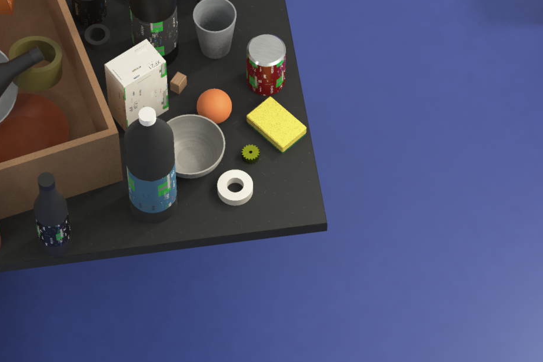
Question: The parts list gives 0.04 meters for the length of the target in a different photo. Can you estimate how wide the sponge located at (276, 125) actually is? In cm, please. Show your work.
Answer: Depth ≈ 412.5 cm
Endpoints: (264, 138), (288, 111)
Size in the image = √((288 - 264)² + (138 - 111)²) = 36 px
Focal length ≈ 2190 px
Actual size = depth · size in the image / focal length = 412.5 · 36 / 2190 = 6.8 cm
